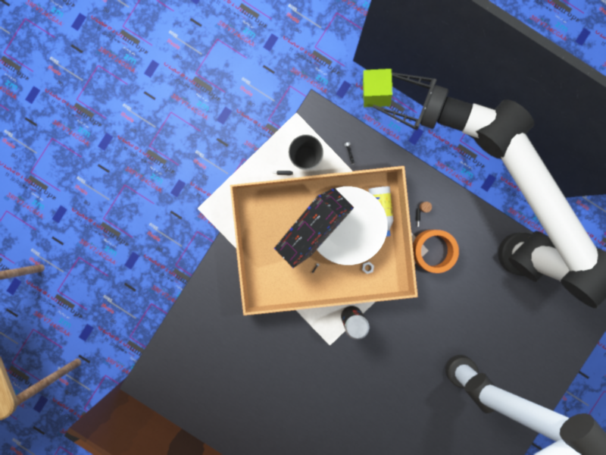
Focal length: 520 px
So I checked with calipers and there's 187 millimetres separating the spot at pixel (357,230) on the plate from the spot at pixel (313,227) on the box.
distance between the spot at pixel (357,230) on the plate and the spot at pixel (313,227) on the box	187 millimetres
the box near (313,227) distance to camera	1184 millimetres
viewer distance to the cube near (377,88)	1127 millimetres
